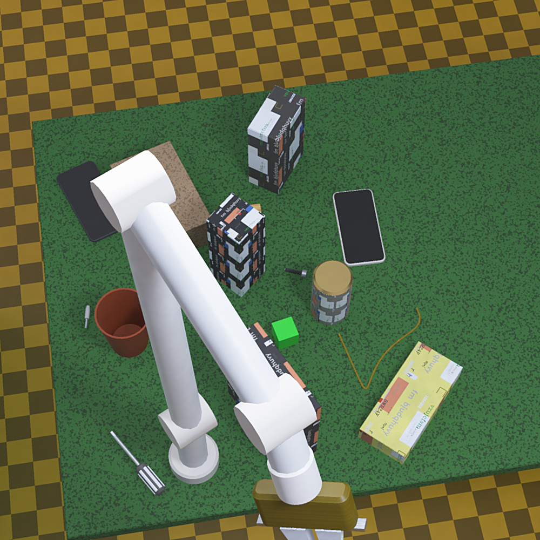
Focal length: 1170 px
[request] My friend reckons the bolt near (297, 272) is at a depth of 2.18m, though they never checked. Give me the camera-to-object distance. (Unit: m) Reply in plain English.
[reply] The distance from the camera to the bolt near (297, 272) is 2.03m.
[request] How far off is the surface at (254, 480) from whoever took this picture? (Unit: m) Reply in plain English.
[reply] Seen from the camera, the surface at (254, 480) lies at a depth of 1.87m.
